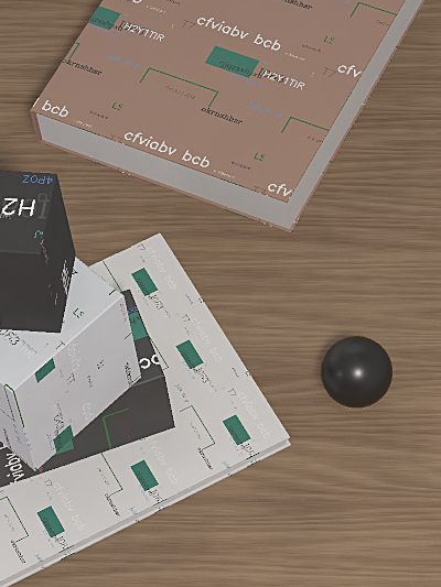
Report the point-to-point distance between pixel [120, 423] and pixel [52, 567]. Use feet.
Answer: My estimate is 0.3 feet.
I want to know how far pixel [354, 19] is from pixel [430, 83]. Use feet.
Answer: About 0.2 feet.
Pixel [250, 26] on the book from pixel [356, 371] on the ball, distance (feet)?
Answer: Around 0.8 feet, point to point.
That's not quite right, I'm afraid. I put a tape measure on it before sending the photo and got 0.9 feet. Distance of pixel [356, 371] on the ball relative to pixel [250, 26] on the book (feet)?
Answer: You said it's 0.9 feet.
